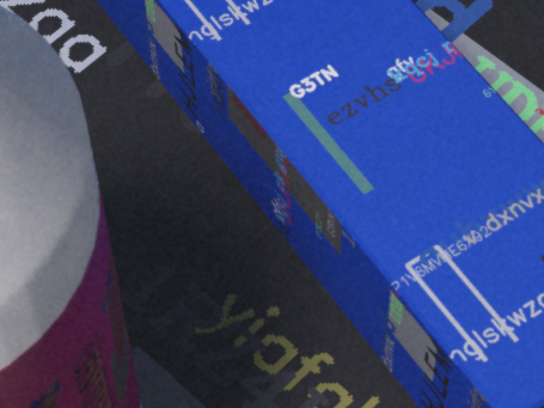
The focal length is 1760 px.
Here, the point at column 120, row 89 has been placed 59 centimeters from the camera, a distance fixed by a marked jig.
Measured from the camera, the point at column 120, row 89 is 59 centimeters away.
